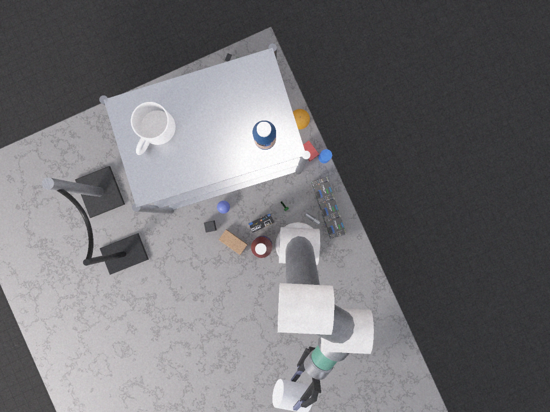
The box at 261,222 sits 1.6 m from the camera.
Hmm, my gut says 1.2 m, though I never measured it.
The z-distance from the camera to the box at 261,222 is 1.6 m.
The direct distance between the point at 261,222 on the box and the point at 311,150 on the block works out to 0.3 m.
